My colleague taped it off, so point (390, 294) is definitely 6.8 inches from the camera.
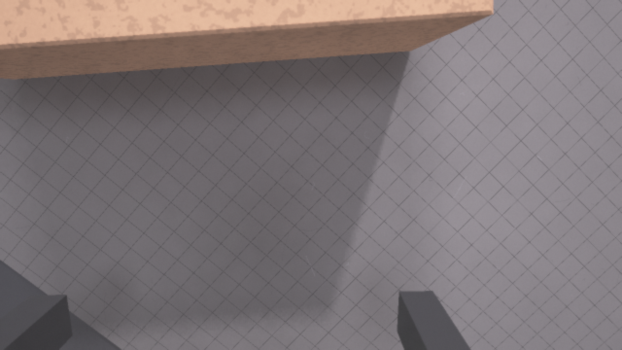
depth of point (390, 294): 6.8 inches.
